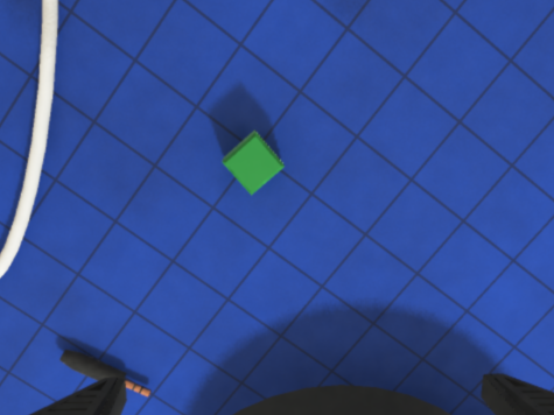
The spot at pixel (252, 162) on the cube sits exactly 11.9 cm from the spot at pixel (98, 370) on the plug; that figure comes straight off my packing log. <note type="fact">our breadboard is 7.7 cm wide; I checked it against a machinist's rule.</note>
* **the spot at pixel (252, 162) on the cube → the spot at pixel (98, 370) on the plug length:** 11.9 cm.
